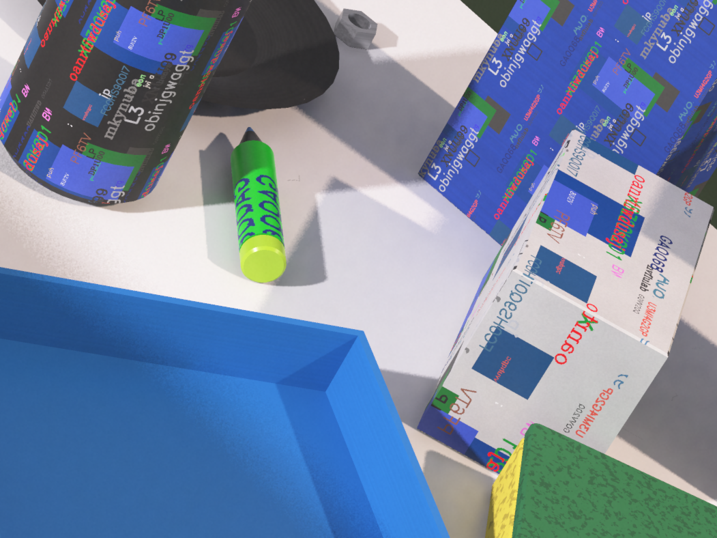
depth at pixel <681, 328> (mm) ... 1256
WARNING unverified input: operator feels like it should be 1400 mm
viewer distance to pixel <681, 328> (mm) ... 1256
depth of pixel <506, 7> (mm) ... 3124
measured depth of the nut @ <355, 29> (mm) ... 1311
